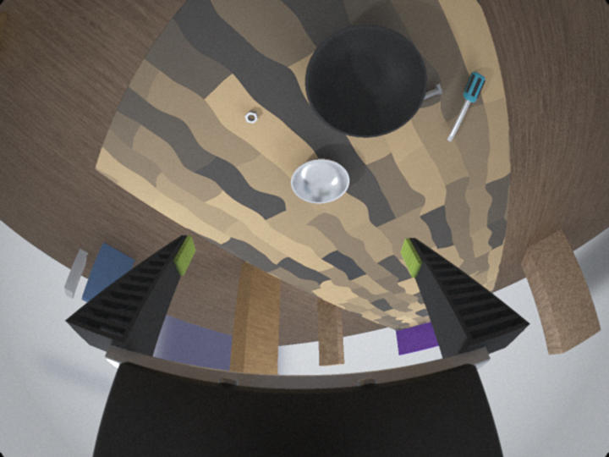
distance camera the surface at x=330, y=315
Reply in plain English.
Roughly 1.514 meters from the viewpoint.

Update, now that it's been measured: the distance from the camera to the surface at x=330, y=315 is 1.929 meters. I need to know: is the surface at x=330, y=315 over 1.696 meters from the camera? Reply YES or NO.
YES

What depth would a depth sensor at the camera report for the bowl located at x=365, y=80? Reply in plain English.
The camera is 0.326 meters from the bowl located at x=365, y=80.

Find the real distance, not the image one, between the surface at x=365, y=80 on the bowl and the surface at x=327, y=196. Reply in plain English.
Straight line: 0.264 meters.

